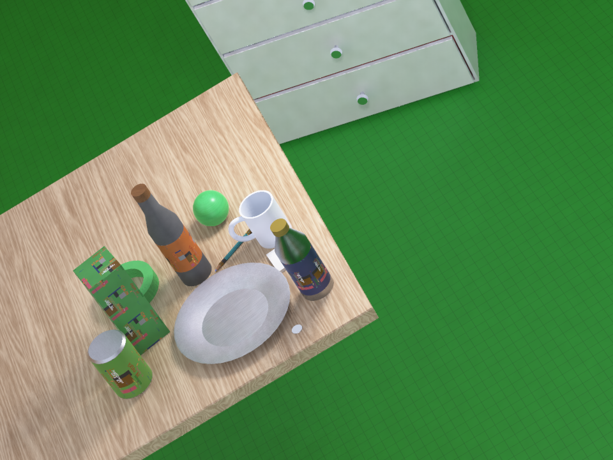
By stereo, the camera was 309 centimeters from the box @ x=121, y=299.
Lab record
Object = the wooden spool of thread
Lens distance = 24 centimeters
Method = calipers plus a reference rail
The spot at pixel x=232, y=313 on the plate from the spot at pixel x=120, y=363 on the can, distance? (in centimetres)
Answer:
Straight line: 20 cm.
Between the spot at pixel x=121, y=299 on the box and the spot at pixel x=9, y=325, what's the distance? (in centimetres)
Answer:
I get 33 cm.
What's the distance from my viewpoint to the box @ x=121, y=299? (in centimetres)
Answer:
Depth: 309 cm.
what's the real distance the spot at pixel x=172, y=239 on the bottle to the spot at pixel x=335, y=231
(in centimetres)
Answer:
103 cm
